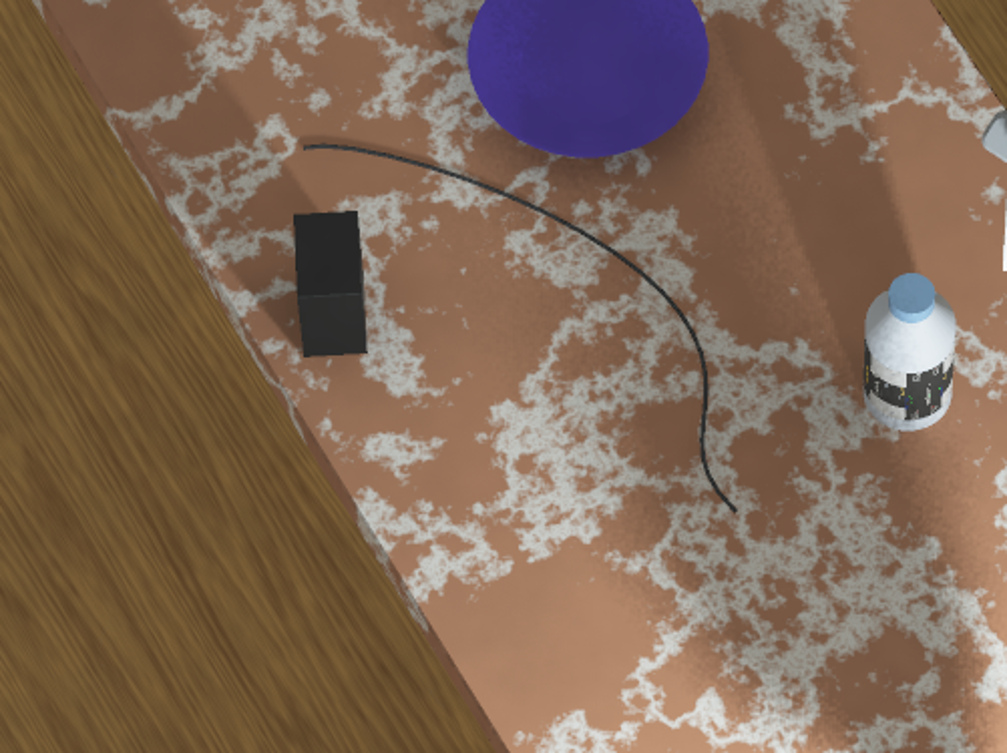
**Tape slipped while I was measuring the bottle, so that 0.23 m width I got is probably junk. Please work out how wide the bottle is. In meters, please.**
The bottle: about 0.06 m.

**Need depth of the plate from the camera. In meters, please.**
Maybe 4.89 m.

